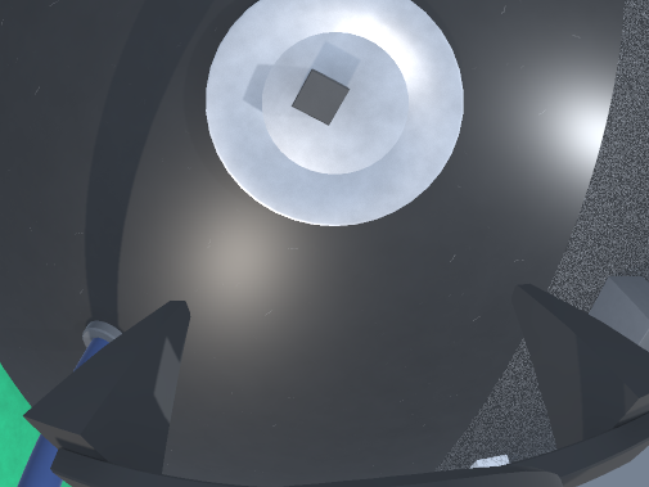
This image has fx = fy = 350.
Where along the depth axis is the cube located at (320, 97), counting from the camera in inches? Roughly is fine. About 11 in from the camera.
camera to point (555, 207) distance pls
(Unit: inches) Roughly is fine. It's 15 in away.
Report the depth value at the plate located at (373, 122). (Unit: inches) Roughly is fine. The plate located at (373, 122) sits about 13 in away.
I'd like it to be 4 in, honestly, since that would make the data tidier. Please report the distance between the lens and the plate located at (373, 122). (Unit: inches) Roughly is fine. Maybe 13 in.
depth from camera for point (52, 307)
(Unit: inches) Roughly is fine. 18 in or so.
